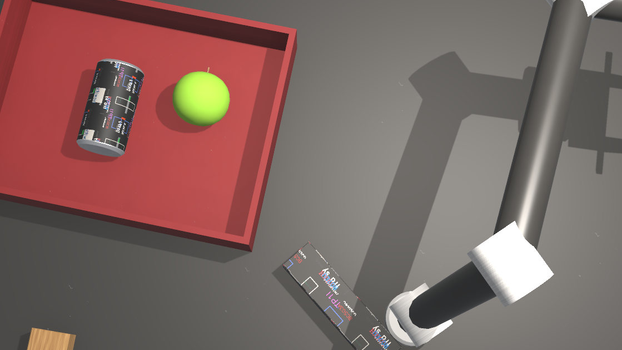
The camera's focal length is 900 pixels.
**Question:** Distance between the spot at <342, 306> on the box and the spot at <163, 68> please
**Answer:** 423 millimeters

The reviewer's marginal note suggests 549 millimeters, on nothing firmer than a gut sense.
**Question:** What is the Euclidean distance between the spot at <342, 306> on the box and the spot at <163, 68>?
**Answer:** 423 millimeters

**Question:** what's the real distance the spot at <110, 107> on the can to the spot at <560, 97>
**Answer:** 606 millimeters

